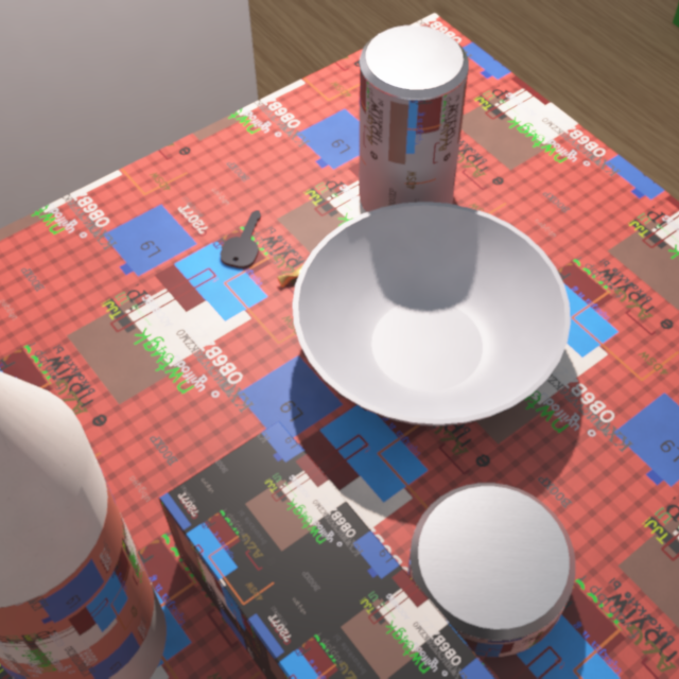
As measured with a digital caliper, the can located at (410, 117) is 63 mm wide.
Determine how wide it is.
63 mm.
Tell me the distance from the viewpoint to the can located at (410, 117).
Roughly 589 mm.
